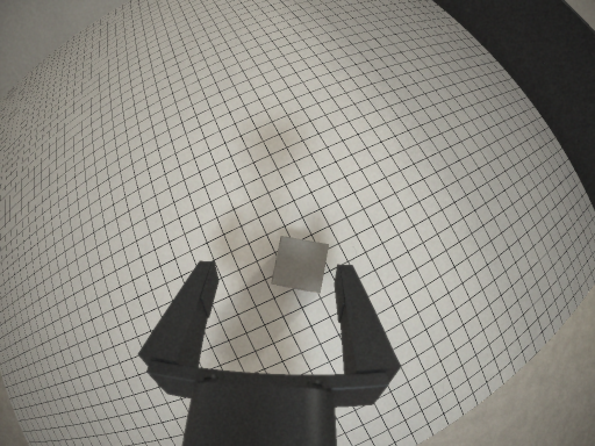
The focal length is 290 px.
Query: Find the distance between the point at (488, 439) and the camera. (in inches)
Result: 31.7 in
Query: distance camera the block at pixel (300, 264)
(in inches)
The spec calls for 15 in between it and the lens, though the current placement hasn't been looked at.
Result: 9.8 in
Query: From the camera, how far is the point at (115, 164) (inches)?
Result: 13.2 in
